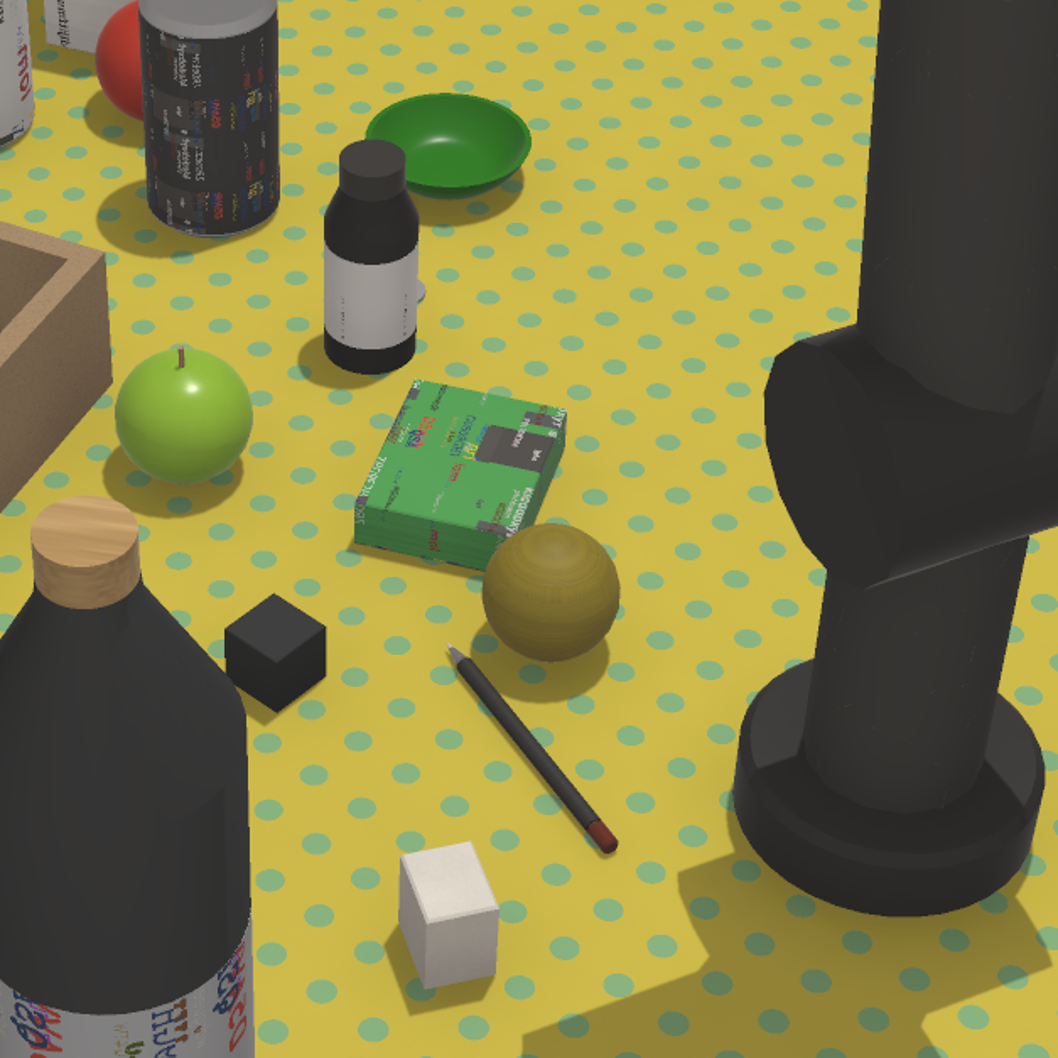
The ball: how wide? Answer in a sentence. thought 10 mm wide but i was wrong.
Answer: The width across the ball works out to 55 mm.
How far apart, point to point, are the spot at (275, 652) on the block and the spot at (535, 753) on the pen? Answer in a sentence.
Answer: Measured point to point, the spot at (275, 652) on the block and the spot at (535, 753) on the pen are 111 mm apart.
